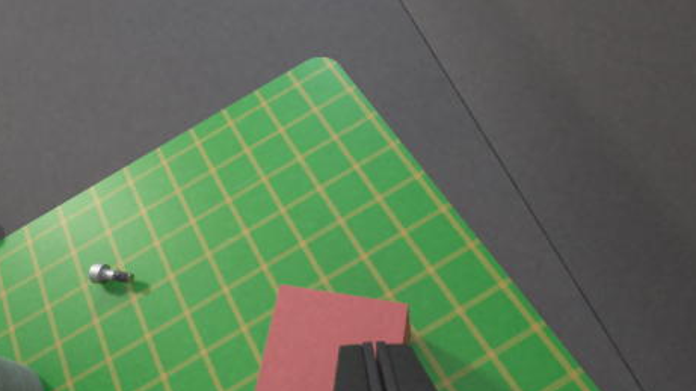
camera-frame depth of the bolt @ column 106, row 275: 10.3 in
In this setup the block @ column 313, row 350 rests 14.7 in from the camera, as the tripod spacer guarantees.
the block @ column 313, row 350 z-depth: 14.7 in
